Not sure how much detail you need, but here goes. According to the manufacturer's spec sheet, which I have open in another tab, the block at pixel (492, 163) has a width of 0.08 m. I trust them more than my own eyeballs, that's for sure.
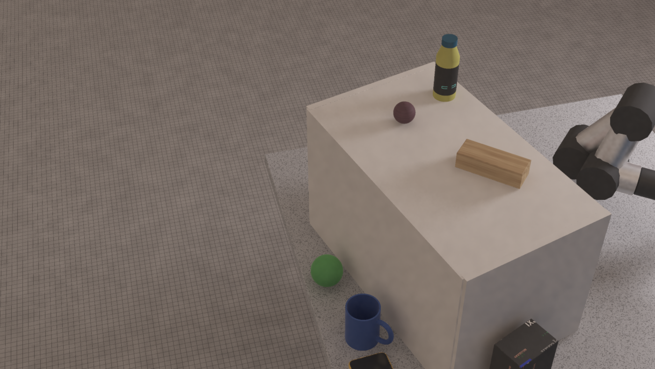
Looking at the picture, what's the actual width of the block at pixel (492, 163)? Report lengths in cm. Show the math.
Real span: about 8.0 cm (as stated)
So the width is 8.0 cm.
